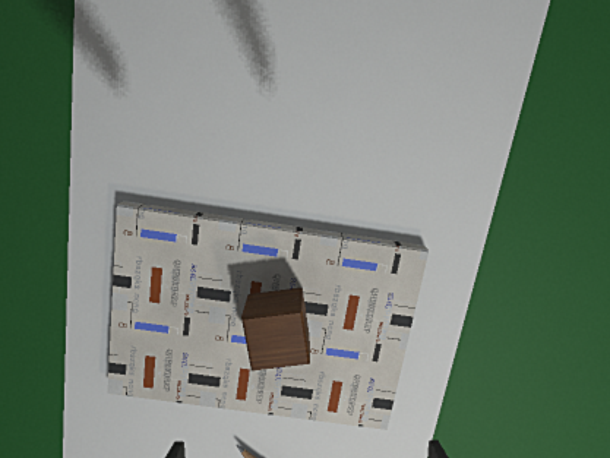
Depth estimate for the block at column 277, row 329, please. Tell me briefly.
About 244 millimeters from the camera.
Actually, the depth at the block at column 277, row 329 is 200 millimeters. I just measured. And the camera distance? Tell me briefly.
200 millimeters, as you mentioned.
